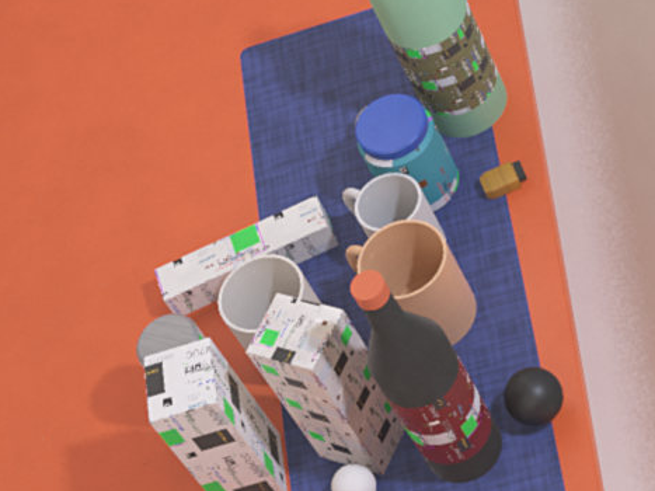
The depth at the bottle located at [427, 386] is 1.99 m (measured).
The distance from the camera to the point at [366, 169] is 2.38 m.
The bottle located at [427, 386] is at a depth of 1.99 m.
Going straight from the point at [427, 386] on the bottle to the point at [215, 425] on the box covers 0.21 m.
